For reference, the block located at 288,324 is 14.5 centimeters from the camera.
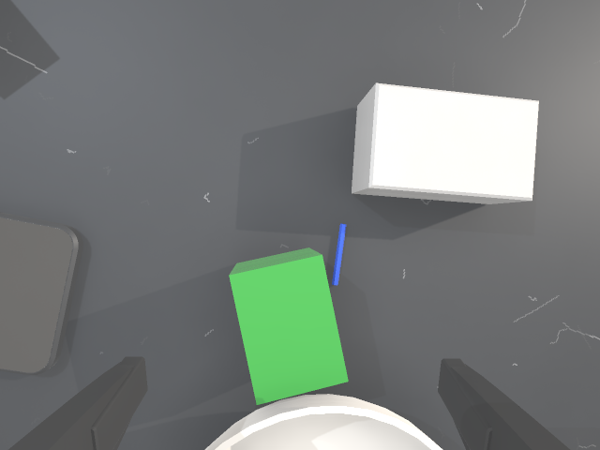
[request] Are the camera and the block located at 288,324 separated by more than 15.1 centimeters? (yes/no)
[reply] No.
